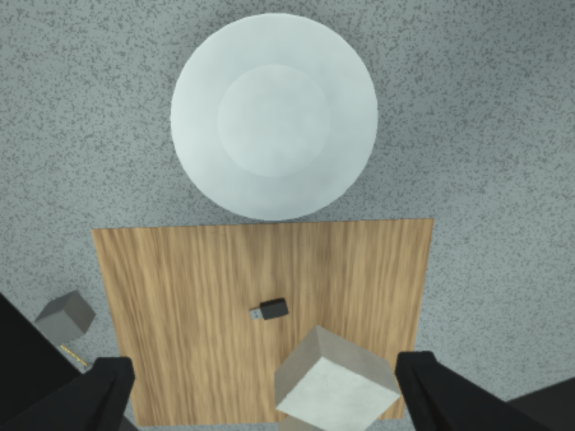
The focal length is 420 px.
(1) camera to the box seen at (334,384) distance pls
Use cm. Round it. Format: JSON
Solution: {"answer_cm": 42}
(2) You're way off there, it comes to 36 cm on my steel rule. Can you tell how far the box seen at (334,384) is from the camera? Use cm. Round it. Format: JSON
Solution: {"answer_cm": 36}
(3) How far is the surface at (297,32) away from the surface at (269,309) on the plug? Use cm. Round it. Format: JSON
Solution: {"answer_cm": 22}
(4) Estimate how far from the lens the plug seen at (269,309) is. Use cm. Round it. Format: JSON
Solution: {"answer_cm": 36}
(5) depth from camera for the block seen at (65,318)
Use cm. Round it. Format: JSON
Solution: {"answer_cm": 33}
